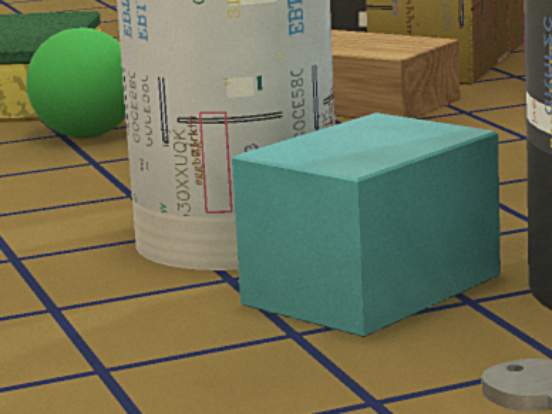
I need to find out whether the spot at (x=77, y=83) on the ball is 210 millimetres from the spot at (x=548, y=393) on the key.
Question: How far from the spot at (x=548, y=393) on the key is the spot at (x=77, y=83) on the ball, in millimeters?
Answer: It's about 282 millimetres.

